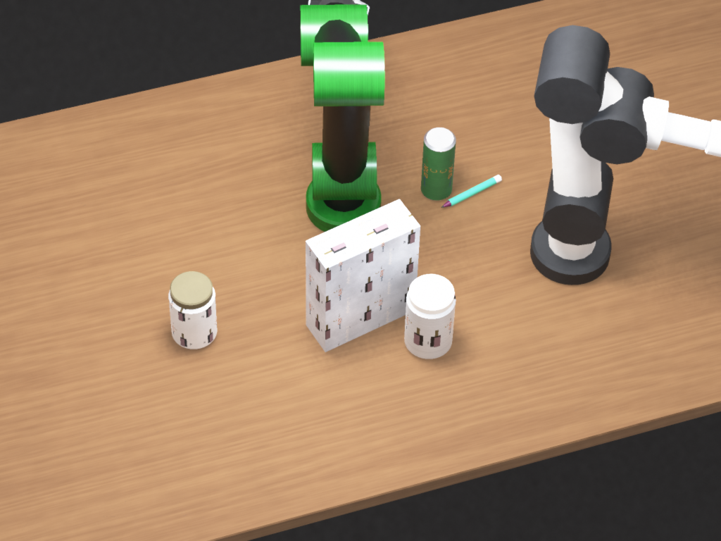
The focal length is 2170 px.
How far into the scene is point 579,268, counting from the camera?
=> 3.54 m
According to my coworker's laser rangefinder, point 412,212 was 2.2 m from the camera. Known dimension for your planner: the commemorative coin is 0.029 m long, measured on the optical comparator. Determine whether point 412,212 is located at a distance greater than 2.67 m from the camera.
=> no
